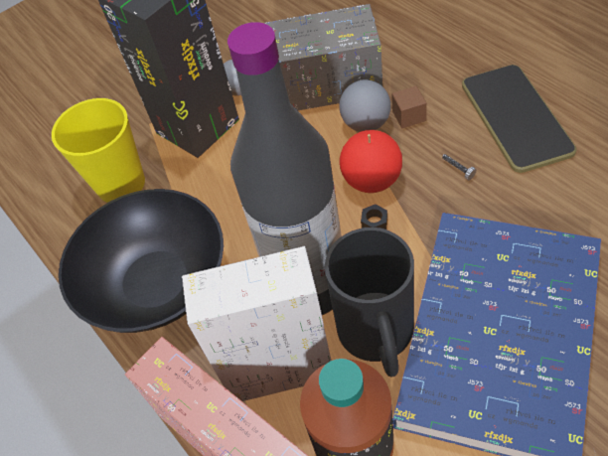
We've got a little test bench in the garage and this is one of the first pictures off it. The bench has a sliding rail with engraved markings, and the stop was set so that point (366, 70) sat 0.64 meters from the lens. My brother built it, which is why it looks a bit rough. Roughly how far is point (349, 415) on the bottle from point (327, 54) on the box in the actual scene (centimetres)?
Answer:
34.4 cm
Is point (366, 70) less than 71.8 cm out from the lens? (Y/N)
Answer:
Y
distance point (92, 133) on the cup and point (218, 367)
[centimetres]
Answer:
27.6 cm
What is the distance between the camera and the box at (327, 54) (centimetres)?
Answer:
62 cm
